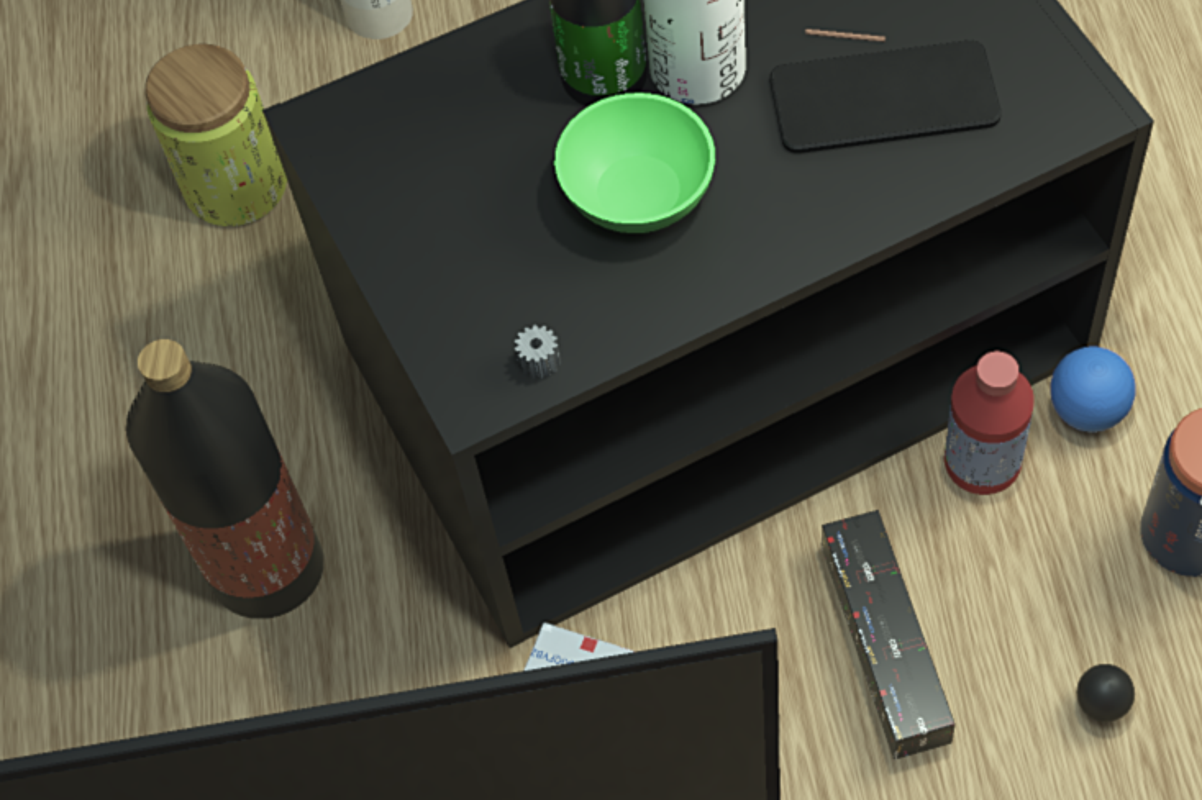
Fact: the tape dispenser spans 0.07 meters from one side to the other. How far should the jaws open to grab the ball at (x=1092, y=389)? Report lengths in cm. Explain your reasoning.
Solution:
Depth ≈ 164.7 cm
Opposite edges: (1063, 418), (1122, 359)
Size in pixels = √((1122 − 1063)² + (418 − 359)²) = 83 px
Focal length ≈ 2130 px
Physical size = depth × size in pixels ÷ focal length = 164.7 × 83 ÷ 2130 = 6.4 cm
